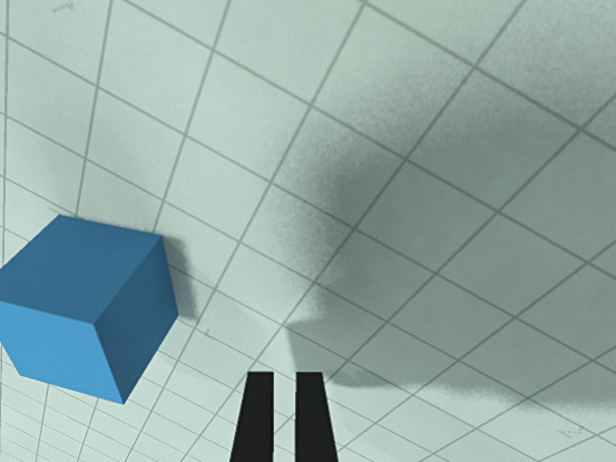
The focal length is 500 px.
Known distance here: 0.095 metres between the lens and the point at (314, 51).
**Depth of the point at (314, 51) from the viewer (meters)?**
0.095

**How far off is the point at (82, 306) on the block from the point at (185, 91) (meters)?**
0.055

